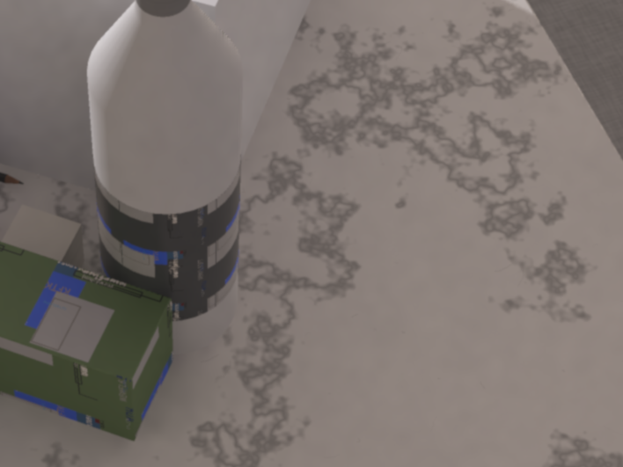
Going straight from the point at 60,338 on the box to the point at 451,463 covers 0.26 m.
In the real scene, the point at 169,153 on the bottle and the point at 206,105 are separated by 0.04 m, point to point.
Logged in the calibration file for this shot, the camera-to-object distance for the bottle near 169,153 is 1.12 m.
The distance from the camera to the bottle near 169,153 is 1.12 m.
